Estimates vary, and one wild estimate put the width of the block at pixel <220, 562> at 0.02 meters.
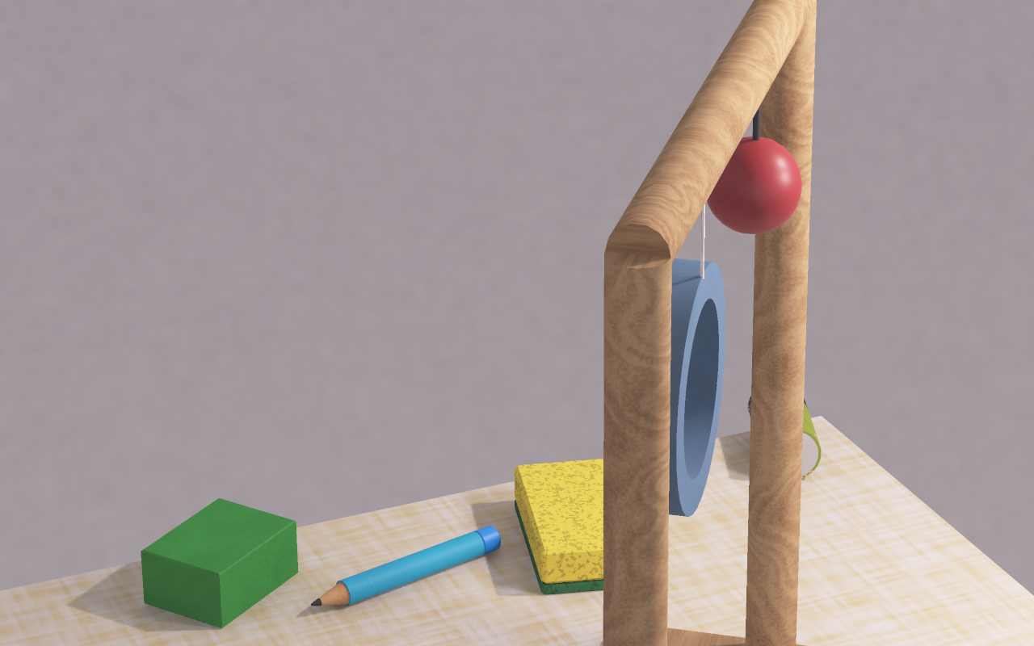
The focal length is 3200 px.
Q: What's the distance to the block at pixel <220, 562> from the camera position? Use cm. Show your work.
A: True span ≈ 8.1 cm
Endpoints: (156, 606), (285, 518)
Span in the image = sqrt((285 - 156)^2 + (606 - 518)^2) = 156 px
Distance from the camera = focal length * true span / span in the image = 3200 * 8.1 / 156 = 166.2 cm
